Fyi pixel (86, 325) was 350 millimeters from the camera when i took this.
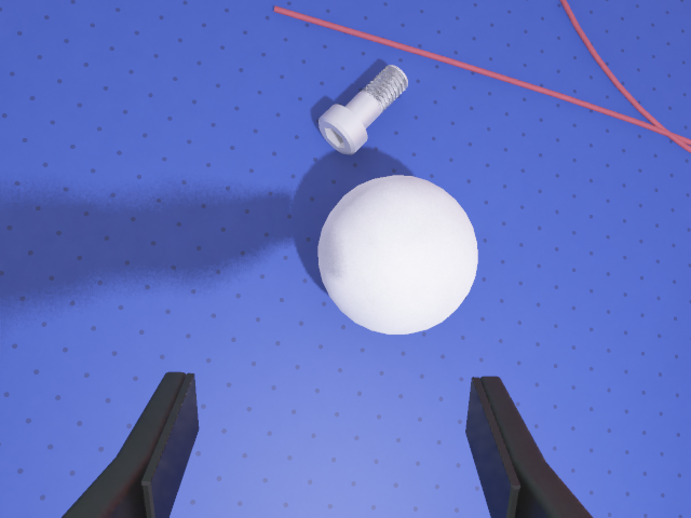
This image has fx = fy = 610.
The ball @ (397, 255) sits 304 millimeters from the camera.
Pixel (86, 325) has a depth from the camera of 350 millimeters.
